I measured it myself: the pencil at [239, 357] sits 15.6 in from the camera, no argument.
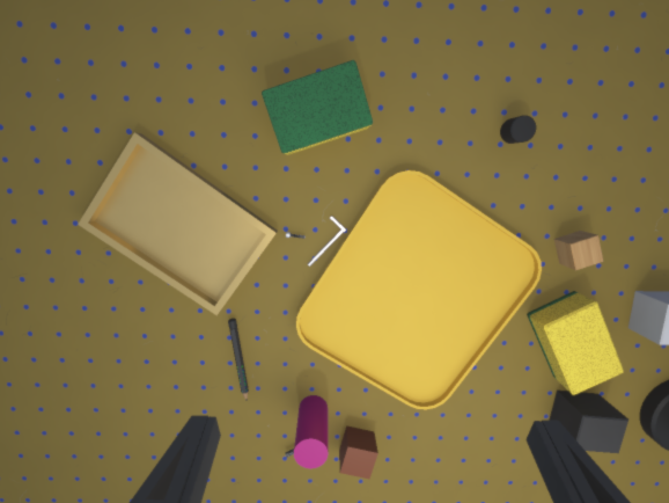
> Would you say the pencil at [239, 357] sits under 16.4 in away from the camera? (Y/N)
Y.
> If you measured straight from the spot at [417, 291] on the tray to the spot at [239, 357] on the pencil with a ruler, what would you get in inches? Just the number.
7.8
